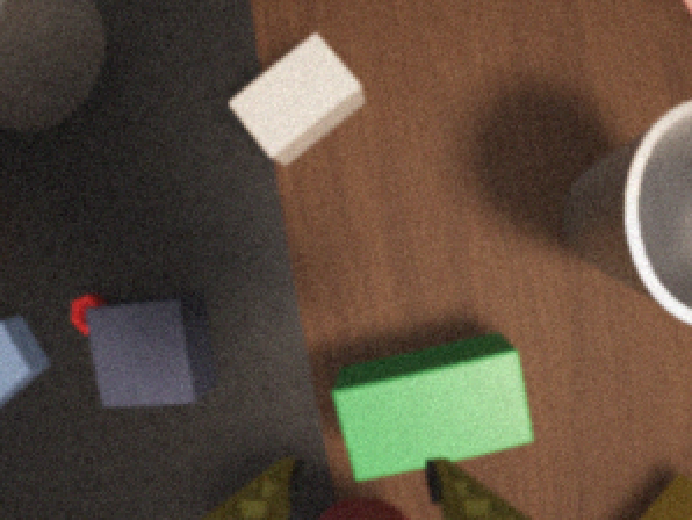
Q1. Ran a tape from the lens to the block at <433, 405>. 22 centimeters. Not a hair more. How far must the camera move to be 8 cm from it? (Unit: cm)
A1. 14 cm

